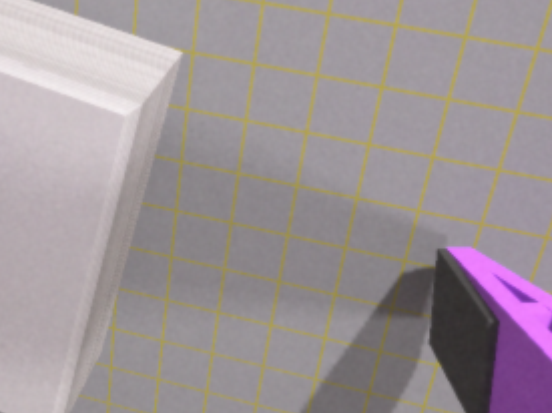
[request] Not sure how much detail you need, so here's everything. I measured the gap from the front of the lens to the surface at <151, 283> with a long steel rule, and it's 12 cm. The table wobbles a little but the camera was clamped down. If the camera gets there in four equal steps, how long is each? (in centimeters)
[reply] That would be 3 cm.
